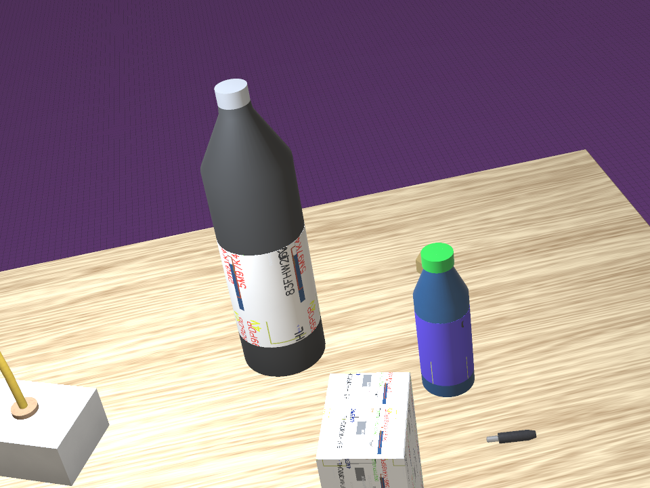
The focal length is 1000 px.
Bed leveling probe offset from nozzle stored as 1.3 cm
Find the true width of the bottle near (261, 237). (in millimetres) 85
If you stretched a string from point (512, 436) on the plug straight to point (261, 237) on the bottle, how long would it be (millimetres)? 295
